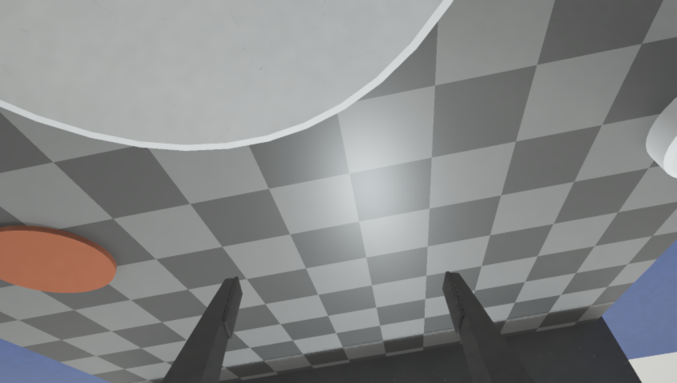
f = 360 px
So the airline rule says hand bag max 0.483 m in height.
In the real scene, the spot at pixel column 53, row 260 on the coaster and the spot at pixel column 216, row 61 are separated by 0.217 m, point to point.
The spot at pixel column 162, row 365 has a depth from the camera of 0.454 m.
